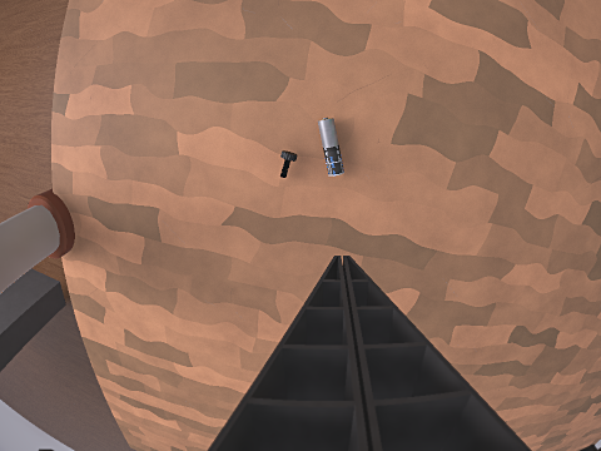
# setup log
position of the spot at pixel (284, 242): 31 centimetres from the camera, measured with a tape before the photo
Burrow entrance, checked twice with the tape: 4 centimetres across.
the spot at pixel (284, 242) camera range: 31 centimetres
